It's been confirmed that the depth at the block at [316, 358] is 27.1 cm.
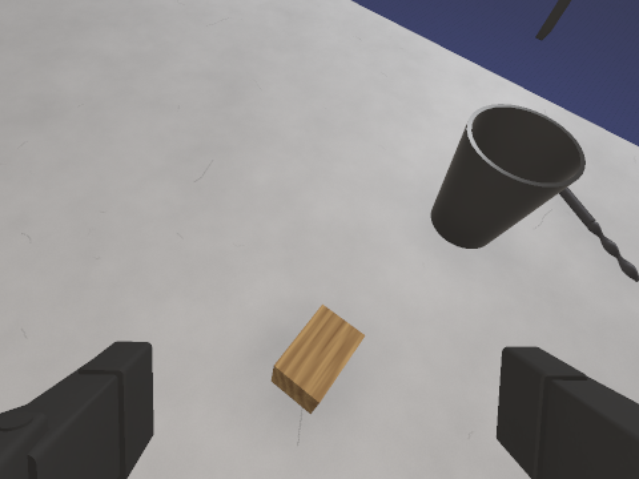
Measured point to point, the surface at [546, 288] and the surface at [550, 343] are 5.9 cm apart.
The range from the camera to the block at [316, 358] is 27.1 cm.
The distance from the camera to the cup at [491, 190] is 32.4 cm.
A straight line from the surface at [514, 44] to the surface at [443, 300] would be 333.4 cm long.
